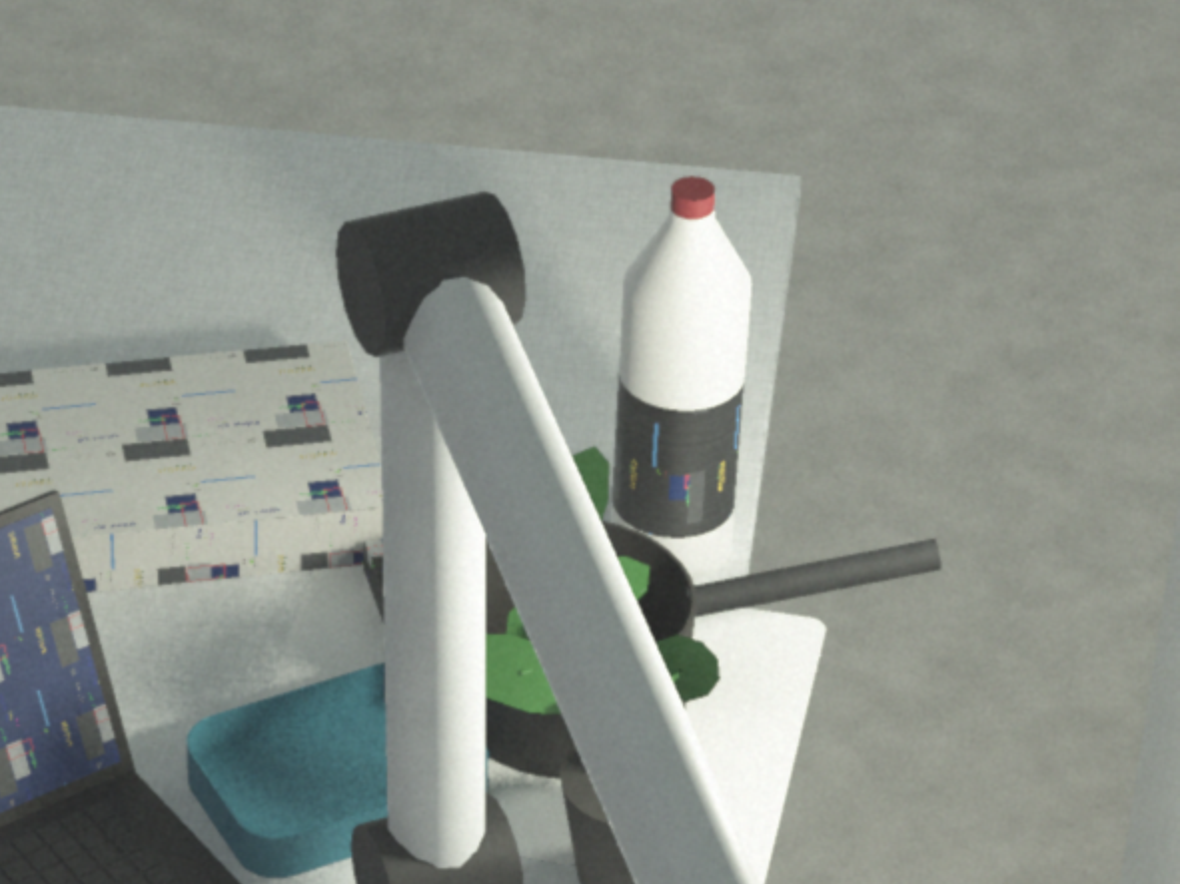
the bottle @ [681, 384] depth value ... 10.4 ft
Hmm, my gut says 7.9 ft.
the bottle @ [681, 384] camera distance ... 10.4 ft
